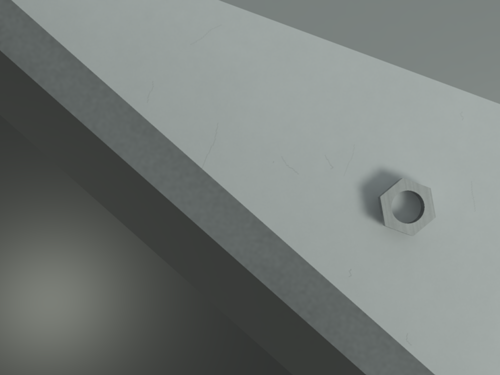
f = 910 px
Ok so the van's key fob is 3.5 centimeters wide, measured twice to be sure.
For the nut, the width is 1.9 centimeters.
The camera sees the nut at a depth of 28.4 centimeters.
